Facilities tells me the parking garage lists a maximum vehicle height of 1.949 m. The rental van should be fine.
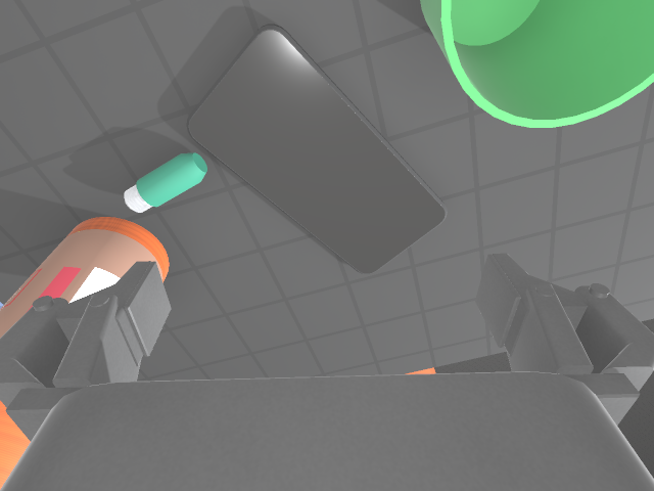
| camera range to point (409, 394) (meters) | 0.069 |
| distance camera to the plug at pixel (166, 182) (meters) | 0.215 |
